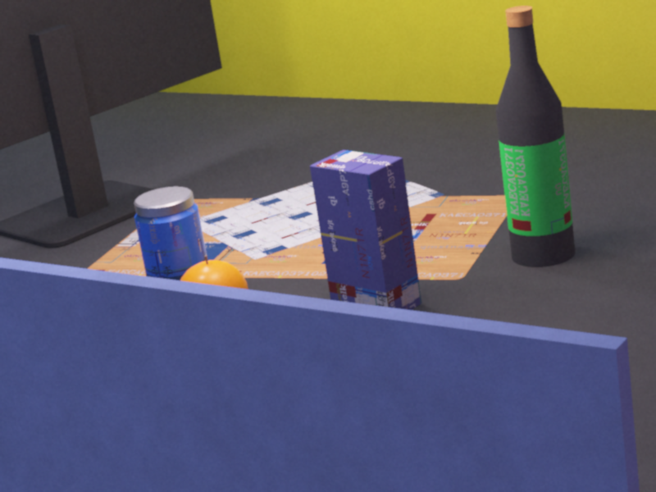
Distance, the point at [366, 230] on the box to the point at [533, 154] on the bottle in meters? Close to 0.22 metres.
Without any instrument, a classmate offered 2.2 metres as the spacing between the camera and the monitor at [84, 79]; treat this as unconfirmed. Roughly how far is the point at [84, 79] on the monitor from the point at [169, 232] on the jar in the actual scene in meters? ~0.49 metres
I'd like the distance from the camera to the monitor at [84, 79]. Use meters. Looks like 2.16 metres.
